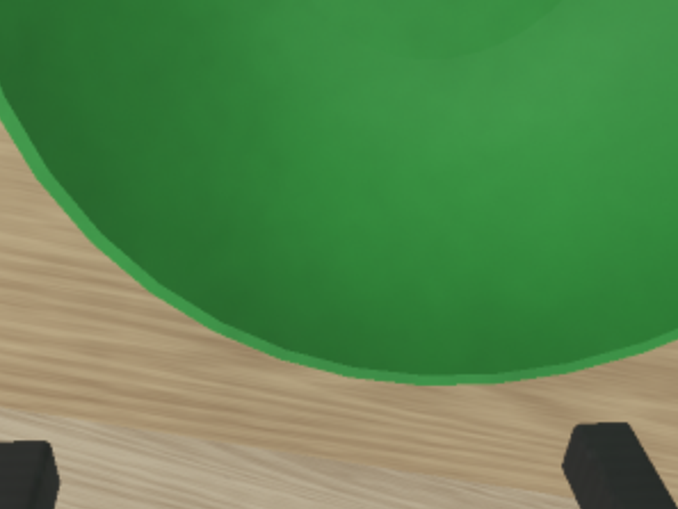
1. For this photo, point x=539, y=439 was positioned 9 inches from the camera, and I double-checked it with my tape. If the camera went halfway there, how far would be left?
4.5 inches.
